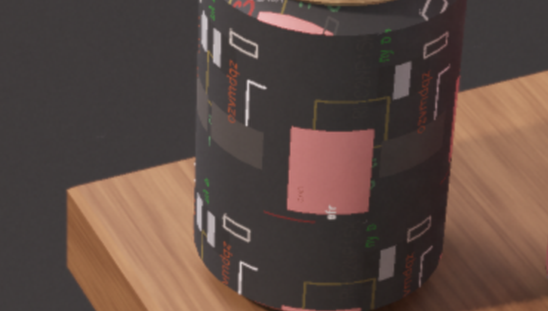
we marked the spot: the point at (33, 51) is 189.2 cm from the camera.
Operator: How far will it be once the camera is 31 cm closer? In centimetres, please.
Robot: 158.2
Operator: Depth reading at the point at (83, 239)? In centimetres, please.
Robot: 67.8
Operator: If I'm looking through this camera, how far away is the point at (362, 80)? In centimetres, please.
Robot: 59.1
